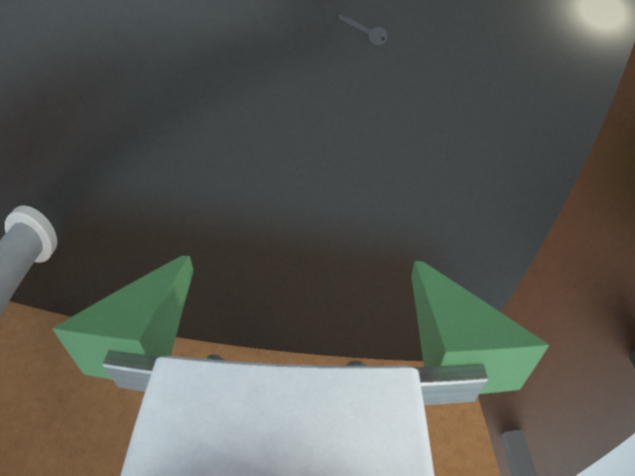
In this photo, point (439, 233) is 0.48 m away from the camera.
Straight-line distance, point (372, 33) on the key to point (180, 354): 0.543 m.
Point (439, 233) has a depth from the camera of 0.48 m.
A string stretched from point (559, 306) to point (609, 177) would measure 0.74 m.
